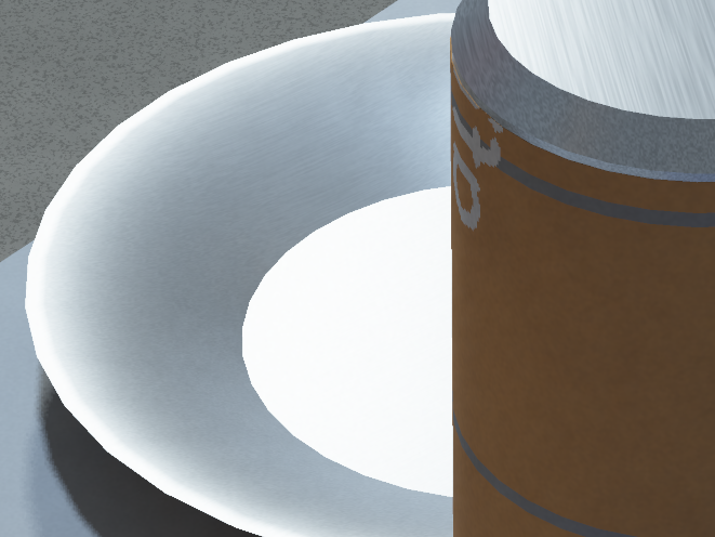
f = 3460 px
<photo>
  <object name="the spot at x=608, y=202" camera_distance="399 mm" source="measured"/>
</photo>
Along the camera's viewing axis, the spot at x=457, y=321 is 436 mm out.
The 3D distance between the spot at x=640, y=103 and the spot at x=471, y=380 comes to 53 mm.
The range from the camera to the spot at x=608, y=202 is 399 mm.
